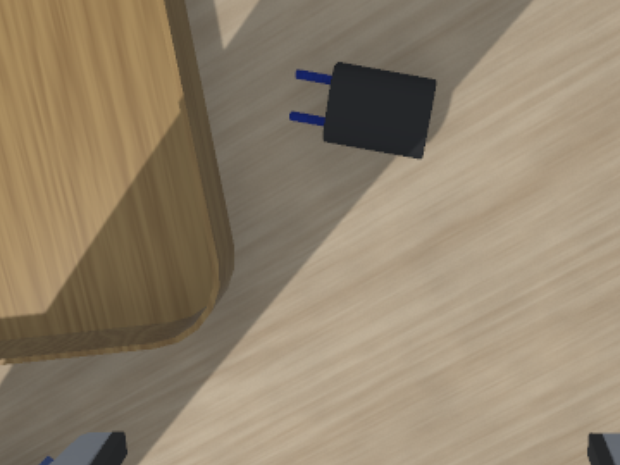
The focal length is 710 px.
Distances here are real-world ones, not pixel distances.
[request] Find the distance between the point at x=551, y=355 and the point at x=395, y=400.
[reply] Somewhere around 8 centimeters.
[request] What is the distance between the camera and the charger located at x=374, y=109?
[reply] About 30 centimeters.
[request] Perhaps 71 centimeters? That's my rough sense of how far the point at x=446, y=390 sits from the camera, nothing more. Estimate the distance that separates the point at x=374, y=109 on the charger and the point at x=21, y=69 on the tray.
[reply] Around 17 centimeters.
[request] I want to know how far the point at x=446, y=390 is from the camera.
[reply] Approximately 36 centimeters.
